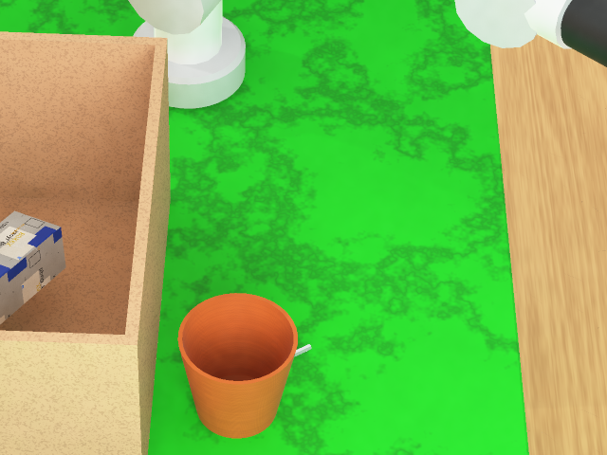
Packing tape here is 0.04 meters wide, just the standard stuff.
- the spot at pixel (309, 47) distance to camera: 1.74 meters.
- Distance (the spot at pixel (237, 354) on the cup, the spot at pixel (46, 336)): 0.22 meters.
